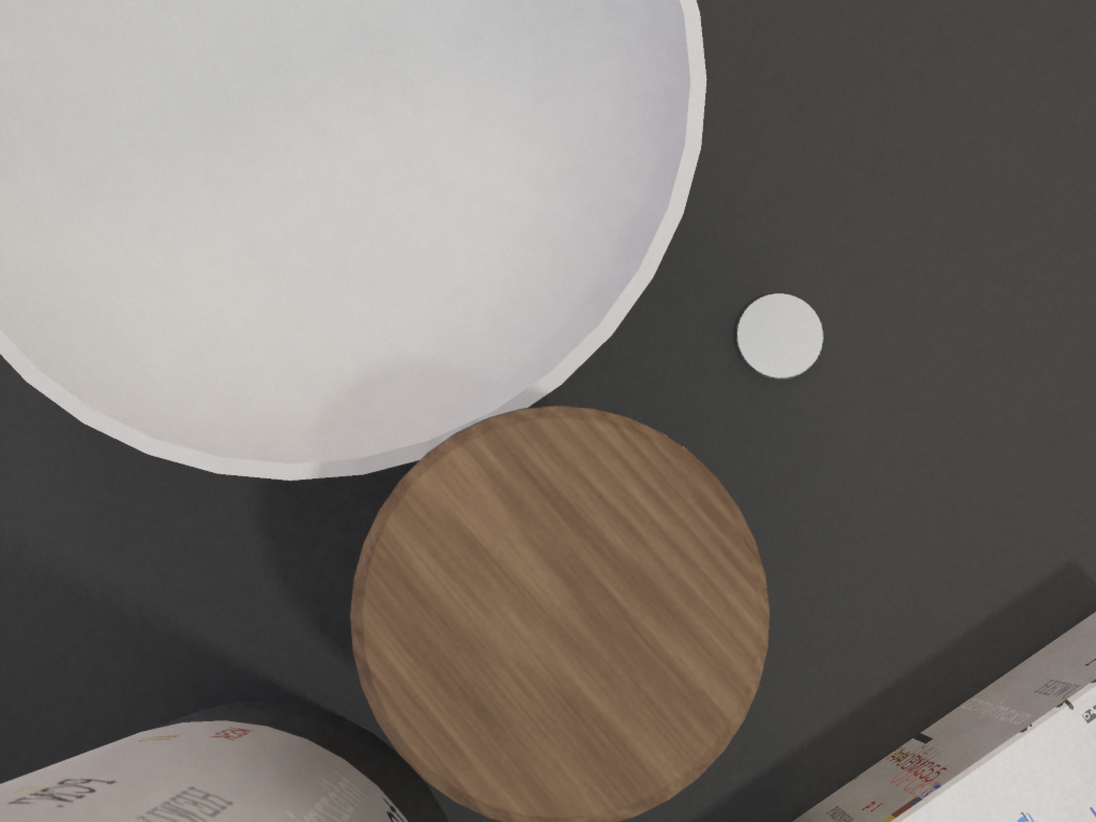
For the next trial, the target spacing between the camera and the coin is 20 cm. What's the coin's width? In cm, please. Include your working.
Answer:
Distance from the camera ≈ 28.4 cm
Edges: (740, 317), (818, 355)
Size in pixels = √((818 − 740)² + (355 − 317)²) = 87 px
Focal length ≈ 1300 px
Real size = distance from the camera × size in pixels ÷ focal length = 28.4 × 87 ÷ 1300 = 1.9 cm
